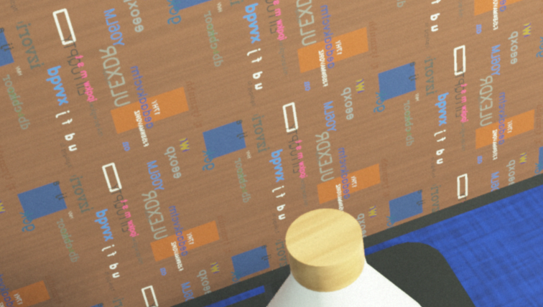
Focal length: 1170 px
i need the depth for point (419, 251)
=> The camera sees point (419, 251) at a depth of 84.1 centimeters.
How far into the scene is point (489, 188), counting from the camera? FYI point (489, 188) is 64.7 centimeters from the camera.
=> The camera sees point (489, 188) at a depth of 64.7 centimeters.
